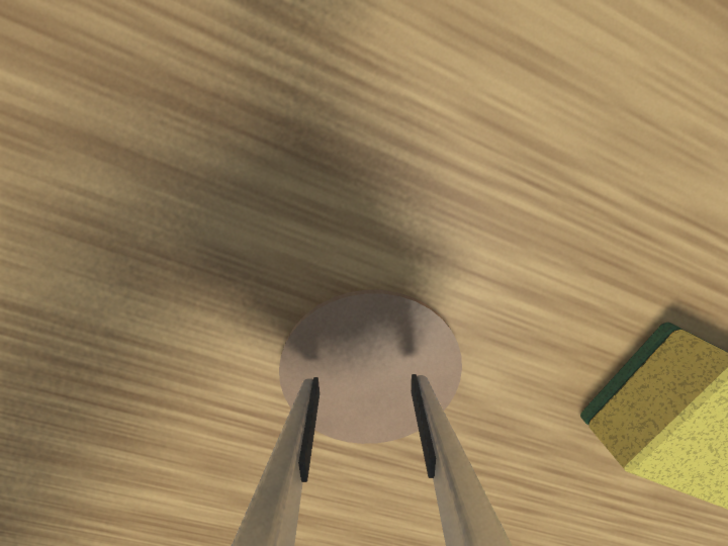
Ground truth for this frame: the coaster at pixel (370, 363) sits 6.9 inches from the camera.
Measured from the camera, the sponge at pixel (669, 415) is 6.3 inches away.
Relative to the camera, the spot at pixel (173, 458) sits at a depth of 7.9 inches.
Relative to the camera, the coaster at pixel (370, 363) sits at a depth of 6.9 inches.
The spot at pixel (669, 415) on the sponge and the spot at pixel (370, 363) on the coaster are 5.7 inches apart.
